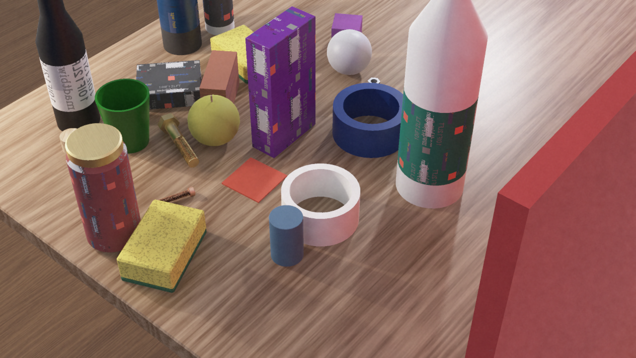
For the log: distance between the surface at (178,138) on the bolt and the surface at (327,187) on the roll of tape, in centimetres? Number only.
22
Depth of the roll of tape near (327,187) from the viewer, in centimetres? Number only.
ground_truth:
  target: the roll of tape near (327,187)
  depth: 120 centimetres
120
